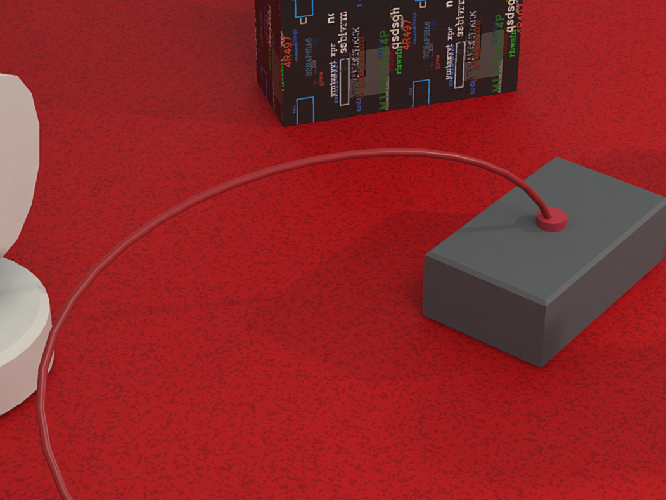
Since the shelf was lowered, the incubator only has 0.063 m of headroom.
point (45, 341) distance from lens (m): 0.83
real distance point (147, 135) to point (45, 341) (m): 0.241
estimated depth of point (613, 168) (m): 1.007
